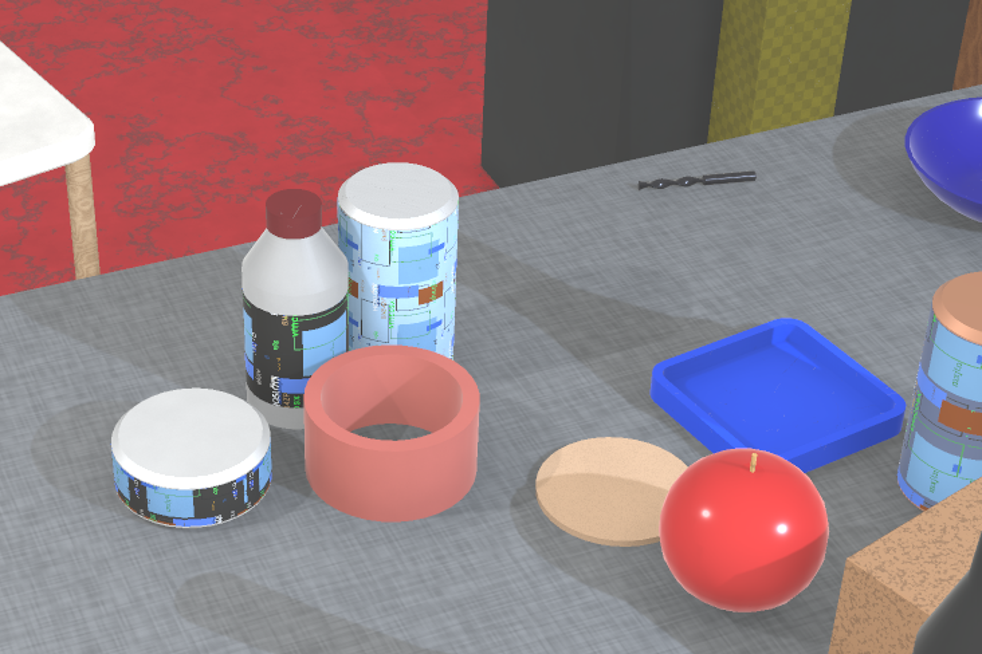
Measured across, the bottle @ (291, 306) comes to 5.7 cm.
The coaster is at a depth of 113.8 cm.
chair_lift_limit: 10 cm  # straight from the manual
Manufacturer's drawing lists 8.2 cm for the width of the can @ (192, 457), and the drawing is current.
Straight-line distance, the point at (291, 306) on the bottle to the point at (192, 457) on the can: 9.8 cm.
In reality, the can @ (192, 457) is 8.2 cm wide.
